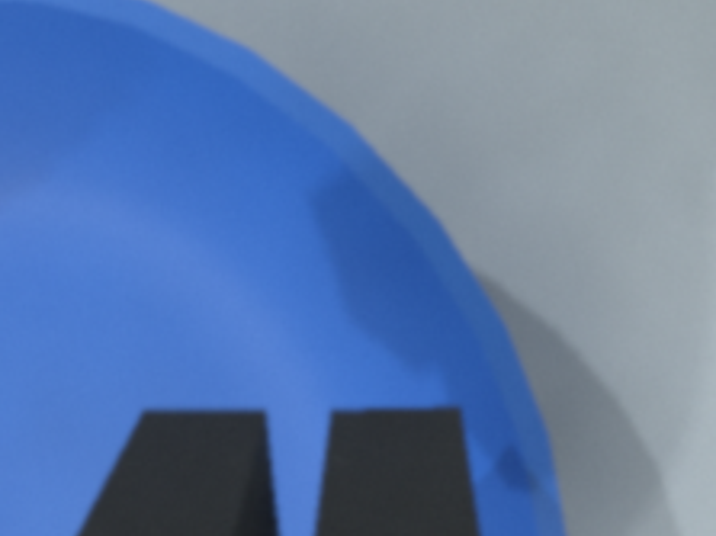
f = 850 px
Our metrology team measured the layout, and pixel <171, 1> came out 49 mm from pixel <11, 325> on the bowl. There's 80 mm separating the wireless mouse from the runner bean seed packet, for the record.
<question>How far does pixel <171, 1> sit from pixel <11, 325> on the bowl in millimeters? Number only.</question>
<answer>49</answer>
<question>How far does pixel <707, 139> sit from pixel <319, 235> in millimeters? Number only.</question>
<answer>49</answer>
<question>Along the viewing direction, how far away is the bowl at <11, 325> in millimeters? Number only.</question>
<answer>111</answer>
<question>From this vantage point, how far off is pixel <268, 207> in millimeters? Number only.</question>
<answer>93</answer>
